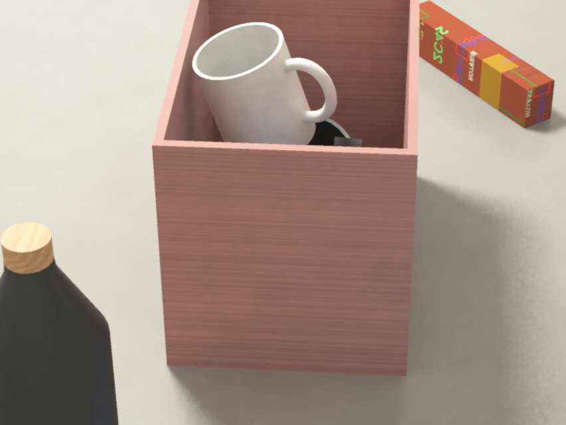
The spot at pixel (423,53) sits 1.7 metres from the camera.
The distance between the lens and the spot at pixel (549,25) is 1.76 metres.
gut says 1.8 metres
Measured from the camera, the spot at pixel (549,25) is 1.76 metres away.
